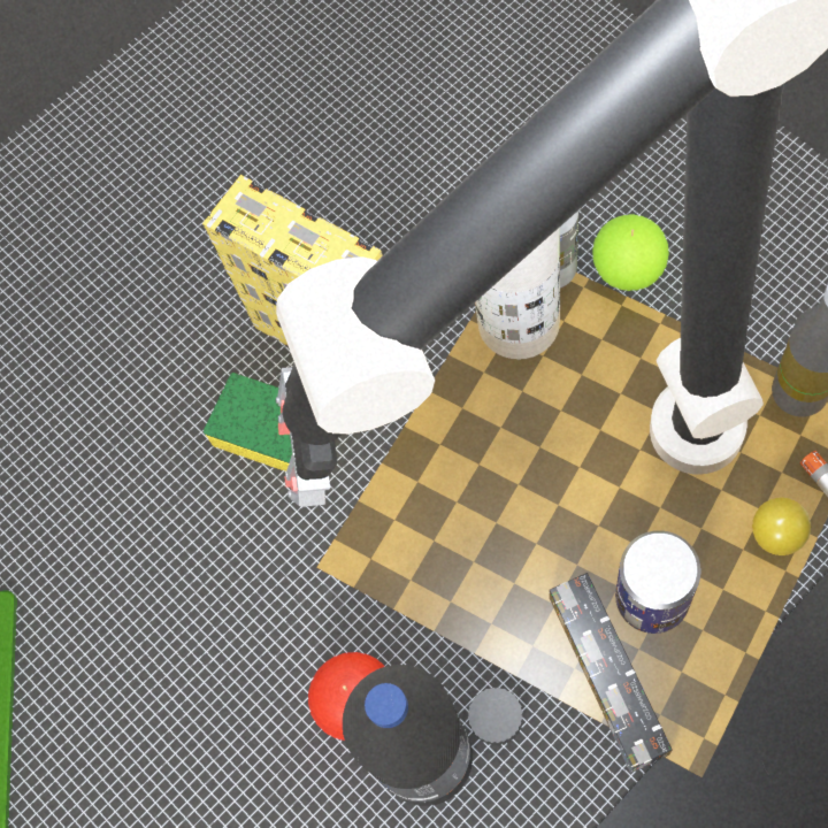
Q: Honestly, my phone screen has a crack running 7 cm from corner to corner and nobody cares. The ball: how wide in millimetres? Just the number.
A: 55
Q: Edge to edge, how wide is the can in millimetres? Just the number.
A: 72
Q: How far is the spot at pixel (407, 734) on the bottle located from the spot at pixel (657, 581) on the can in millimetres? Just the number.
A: 305
